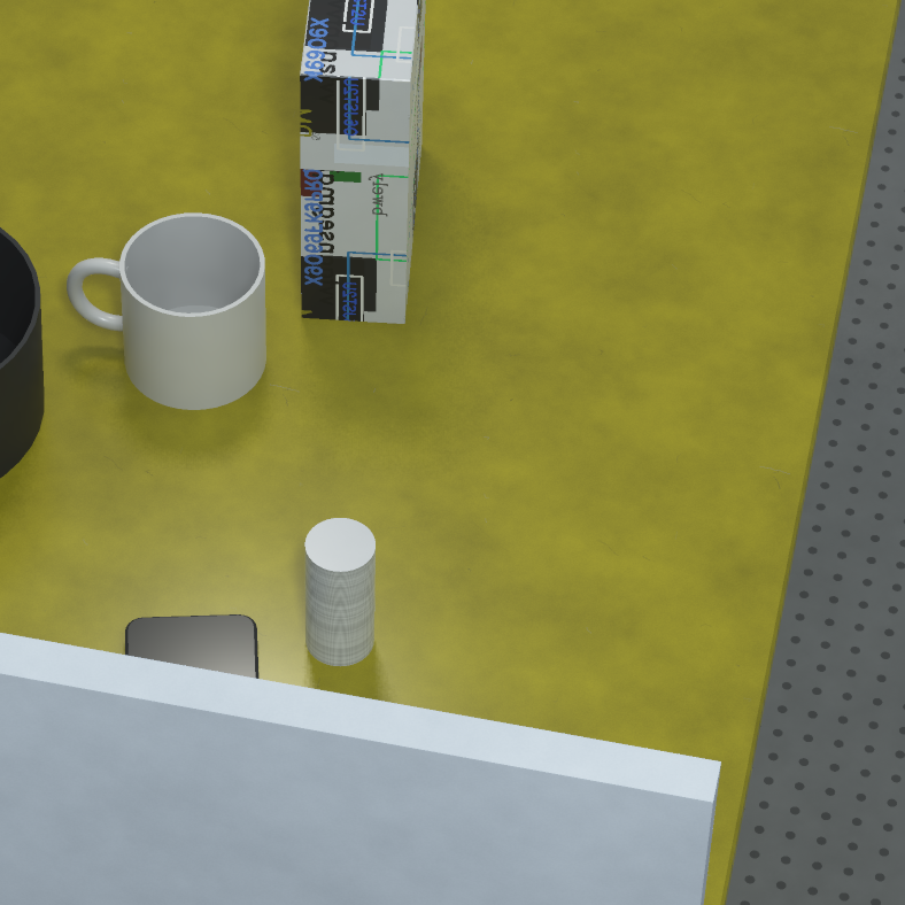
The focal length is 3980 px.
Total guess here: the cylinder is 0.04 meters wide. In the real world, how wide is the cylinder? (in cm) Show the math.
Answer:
Distance from the camera ≈ 228.2 cm
Endpoints: (306, 592), (374, 592)
Size in pixels = 374 − 306 = 68 px
Physical size = distance from the camera × size in pixels ÷ focal length = 228.2 × 68 ÷ 3980 = 3.9 cm
